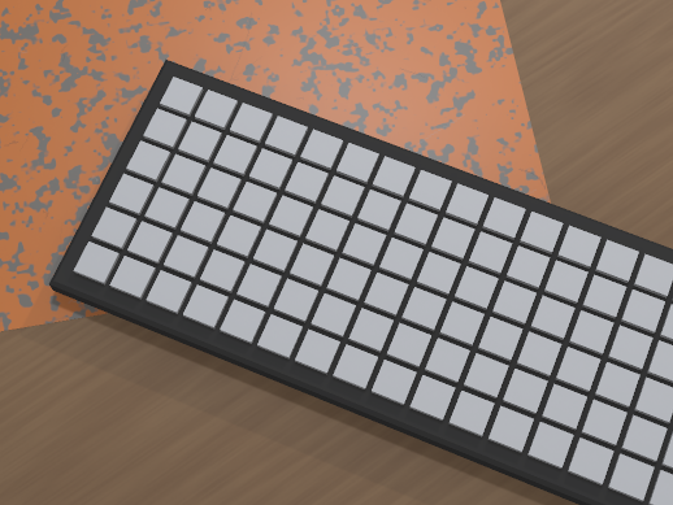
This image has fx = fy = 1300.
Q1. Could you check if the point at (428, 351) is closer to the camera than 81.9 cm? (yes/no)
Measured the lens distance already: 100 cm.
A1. No.

